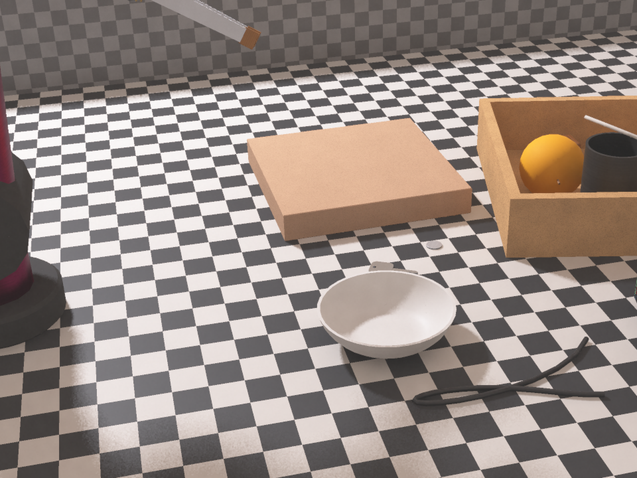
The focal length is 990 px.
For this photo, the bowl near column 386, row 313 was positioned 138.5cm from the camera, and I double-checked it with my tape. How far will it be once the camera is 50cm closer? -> 88.5cm.
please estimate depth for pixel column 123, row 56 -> 220.9cm.
